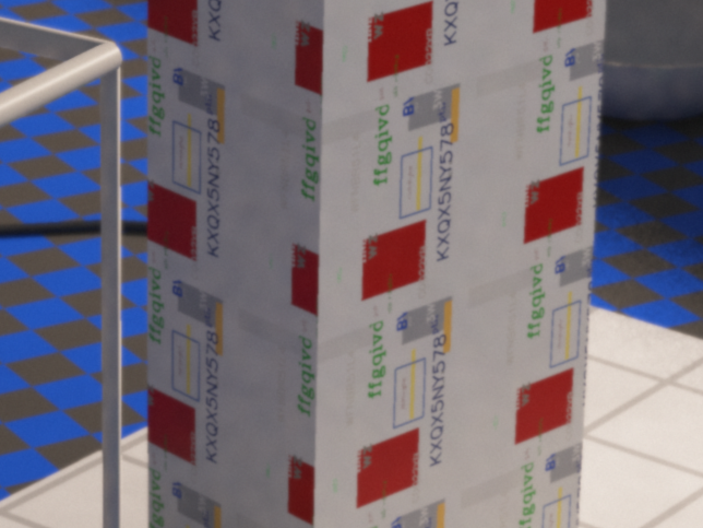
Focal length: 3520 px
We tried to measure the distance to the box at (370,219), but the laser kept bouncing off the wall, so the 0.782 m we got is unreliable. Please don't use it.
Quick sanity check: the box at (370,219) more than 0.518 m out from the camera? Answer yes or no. yes
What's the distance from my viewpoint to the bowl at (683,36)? Approximately 1.199 m.
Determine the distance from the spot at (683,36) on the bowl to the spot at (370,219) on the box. Approximately 0.446 m.
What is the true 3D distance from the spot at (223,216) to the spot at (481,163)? ~0.06 m
